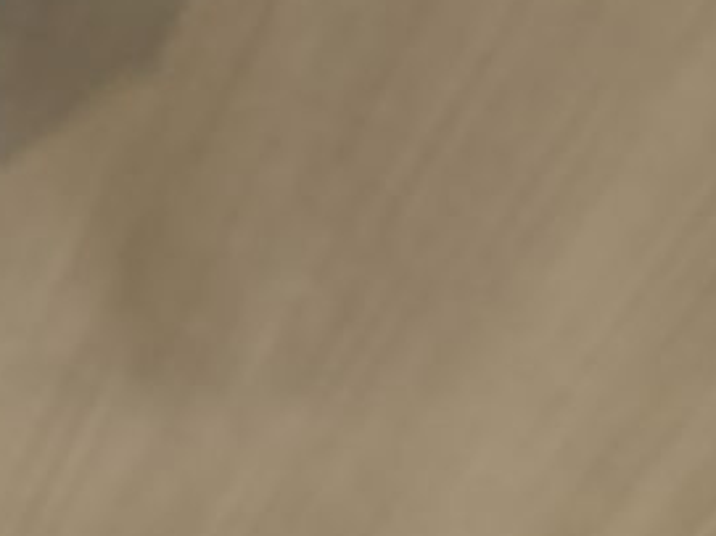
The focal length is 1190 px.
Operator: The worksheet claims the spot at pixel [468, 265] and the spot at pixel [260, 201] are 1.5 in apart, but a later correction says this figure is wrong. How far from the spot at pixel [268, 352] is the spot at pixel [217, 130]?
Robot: 1.3 in
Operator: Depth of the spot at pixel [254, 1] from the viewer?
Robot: 5.3 in
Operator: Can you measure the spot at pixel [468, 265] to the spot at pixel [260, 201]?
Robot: 1.1 in
